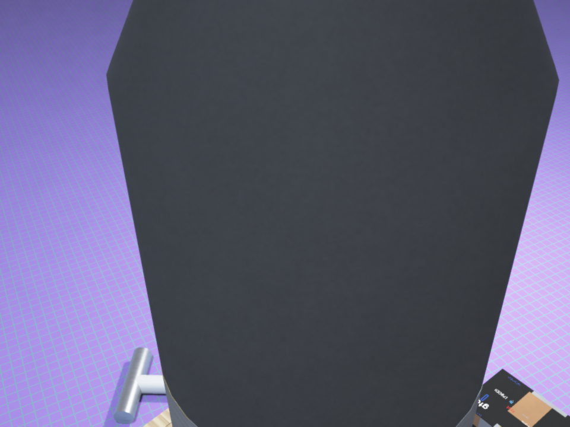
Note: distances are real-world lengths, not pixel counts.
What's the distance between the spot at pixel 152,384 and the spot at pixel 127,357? 9 cm
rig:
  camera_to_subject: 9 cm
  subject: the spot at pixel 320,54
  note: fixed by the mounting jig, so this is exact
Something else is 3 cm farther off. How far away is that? 12 cm
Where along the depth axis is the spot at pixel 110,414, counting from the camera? 85 cm
